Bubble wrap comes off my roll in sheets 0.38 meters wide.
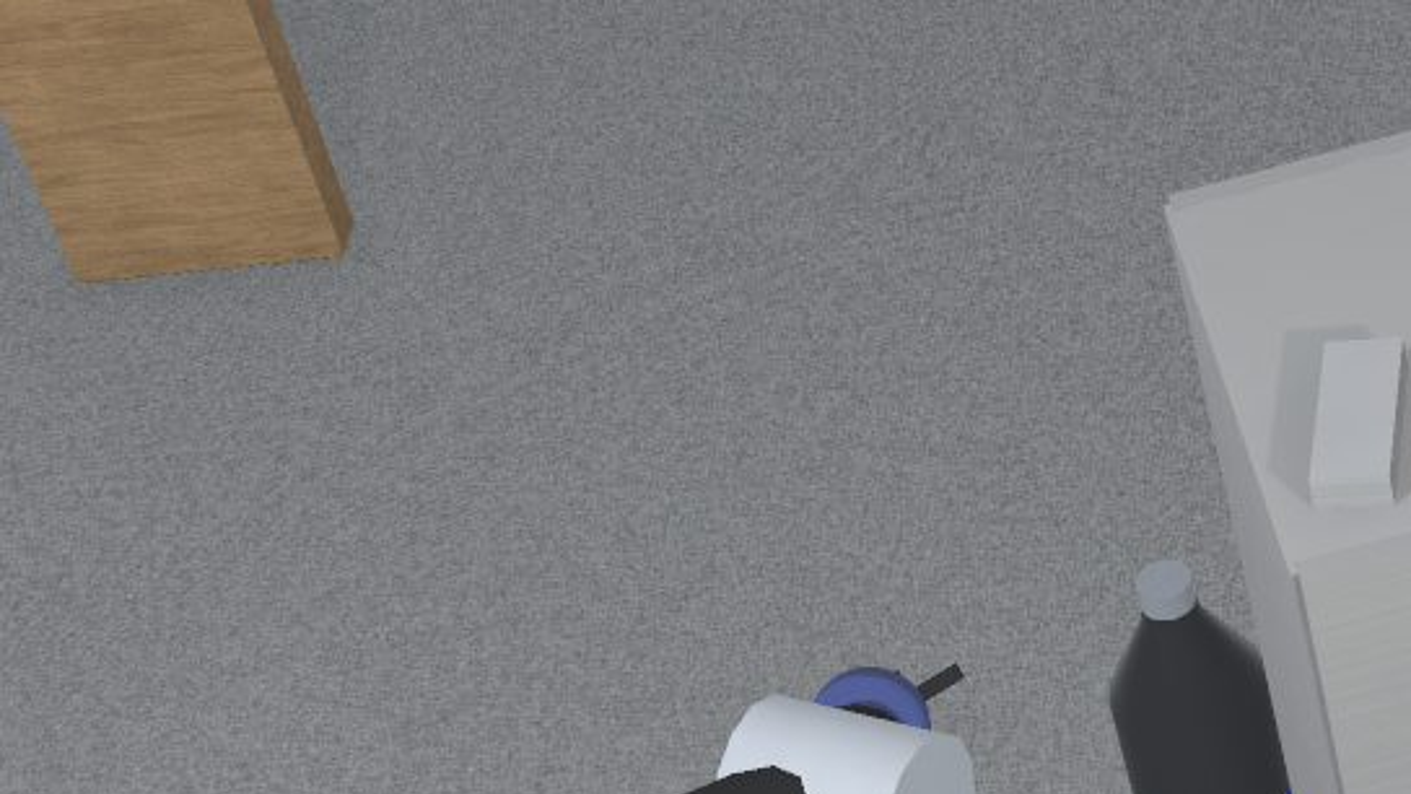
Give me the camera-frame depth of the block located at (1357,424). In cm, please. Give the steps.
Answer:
True size ≈ 3.8 cm
Edge pixels: (1317, 420), (1402, 428)
Size in pixels = √((1402 − 1317)² + (428 − 420)²) = 85 px
Focal length ≈ 4390 px
Depth = focal length × true size ÷ size in pixels = 4390 × 3.8 ÷ 85 = 196.3 cm
